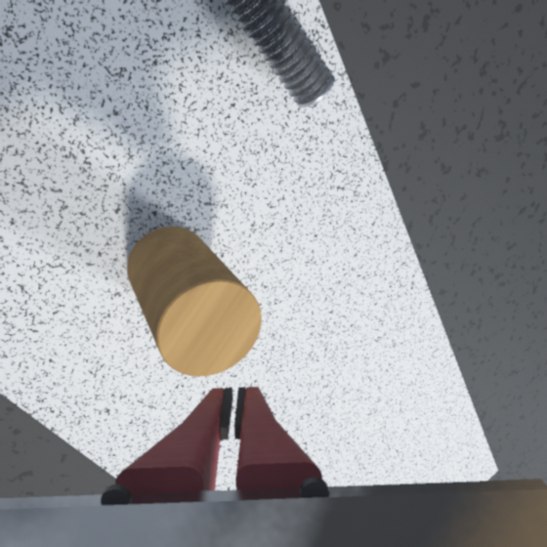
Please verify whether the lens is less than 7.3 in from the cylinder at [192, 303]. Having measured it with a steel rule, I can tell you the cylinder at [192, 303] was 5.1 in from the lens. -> yes
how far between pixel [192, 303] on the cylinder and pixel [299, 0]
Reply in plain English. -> It comes to 4.5 in.
